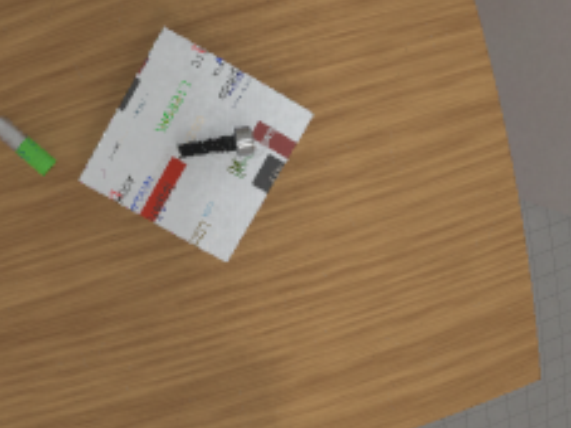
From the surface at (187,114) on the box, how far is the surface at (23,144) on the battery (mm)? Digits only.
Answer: 113
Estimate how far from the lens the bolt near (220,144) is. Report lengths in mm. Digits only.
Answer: 394
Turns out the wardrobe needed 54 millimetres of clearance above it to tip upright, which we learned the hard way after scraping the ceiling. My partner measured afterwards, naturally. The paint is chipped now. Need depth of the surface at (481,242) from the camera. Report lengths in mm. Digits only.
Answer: 486
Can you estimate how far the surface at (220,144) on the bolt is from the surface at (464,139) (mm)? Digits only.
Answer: 190
